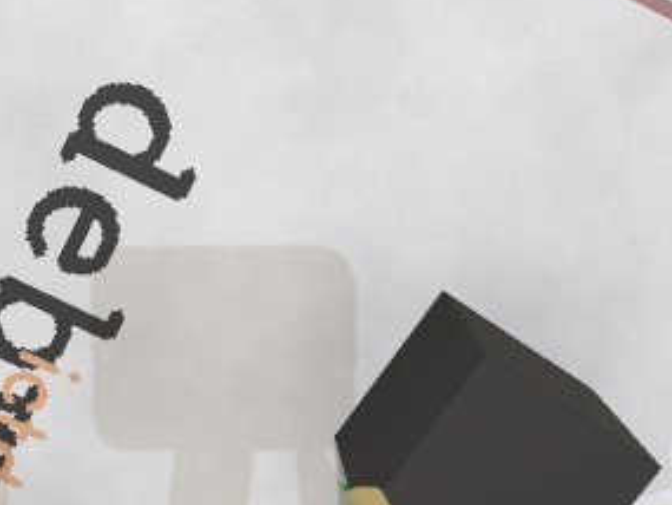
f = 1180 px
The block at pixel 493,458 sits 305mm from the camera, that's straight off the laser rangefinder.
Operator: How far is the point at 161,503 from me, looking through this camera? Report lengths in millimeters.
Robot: 357
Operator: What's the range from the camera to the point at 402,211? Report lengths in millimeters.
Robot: 342
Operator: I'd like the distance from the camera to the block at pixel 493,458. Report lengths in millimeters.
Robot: 305
